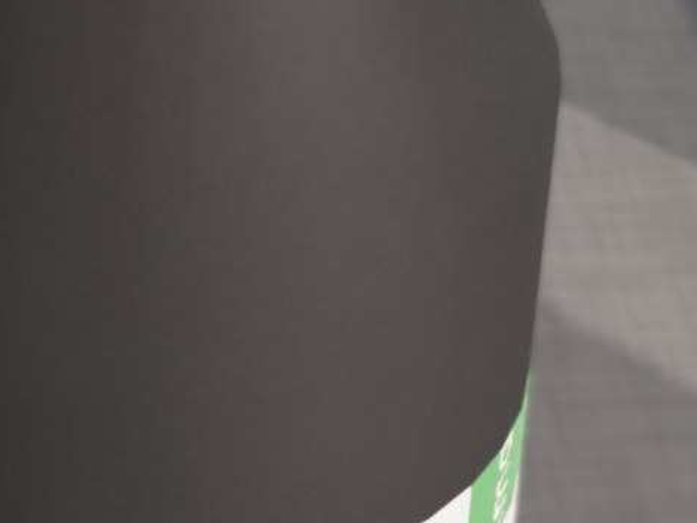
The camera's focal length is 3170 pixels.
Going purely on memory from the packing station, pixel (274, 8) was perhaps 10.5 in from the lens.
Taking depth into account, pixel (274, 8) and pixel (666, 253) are 12.8 in apart.
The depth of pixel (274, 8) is 10.8 in.
